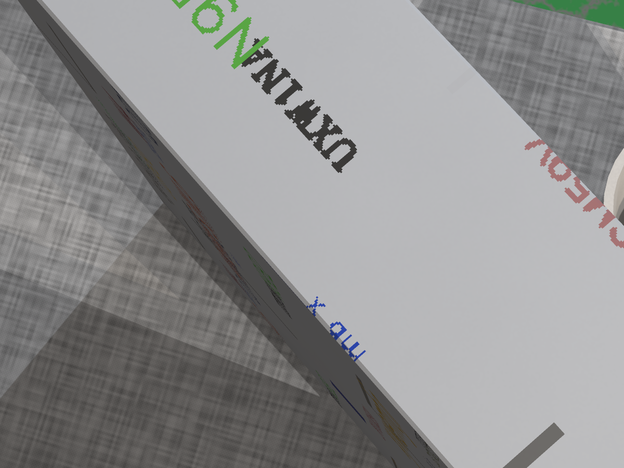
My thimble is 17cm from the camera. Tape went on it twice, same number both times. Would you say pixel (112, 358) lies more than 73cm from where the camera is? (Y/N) N.
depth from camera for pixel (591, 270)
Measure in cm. 32cm.
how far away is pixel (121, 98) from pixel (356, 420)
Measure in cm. 25cm.
